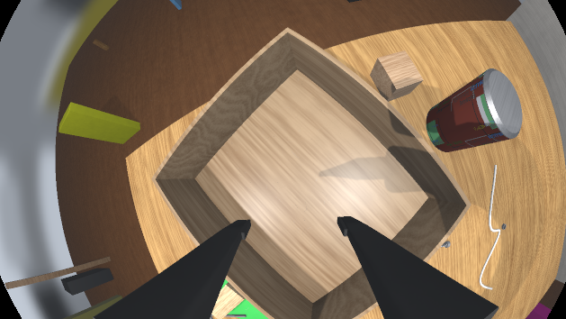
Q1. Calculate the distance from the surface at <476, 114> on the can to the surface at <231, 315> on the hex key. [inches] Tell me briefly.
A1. Looks like 15.8 inches.

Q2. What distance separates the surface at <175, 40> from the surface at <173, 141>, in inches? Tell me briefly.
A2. My estimate is 60.1 inches.

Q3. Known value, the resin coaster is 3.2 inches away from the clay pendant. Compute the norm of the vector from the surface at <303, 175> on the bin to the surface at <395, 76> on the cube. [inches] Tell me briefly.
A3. Just about 6.2 inches.

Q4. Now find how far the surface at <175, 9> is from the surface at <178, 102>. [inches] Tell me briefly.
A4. Just about 45.9 inches.

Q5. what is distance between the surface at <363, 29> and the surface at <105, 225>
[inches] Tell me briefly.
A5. Estimated: 107.4 inches.

